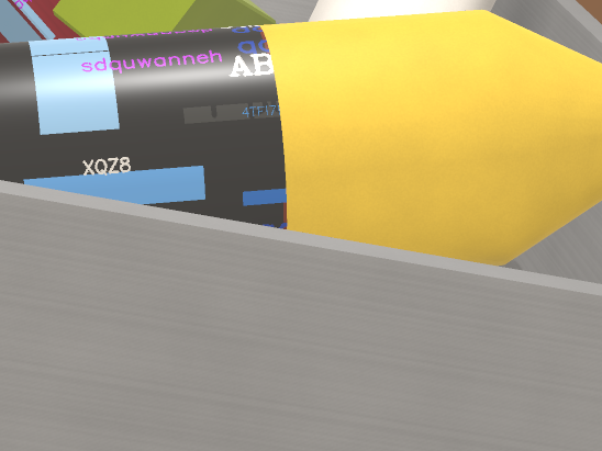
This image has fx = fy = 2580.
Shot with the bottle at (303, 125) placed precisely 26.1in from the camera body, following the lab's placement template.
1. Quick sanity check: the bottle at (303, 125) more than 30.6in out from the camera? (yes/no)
No
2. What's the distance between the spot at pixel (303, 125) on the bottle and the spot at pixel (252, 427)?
3.9in
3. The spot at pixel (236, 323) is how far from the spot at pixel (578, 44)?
14.5in
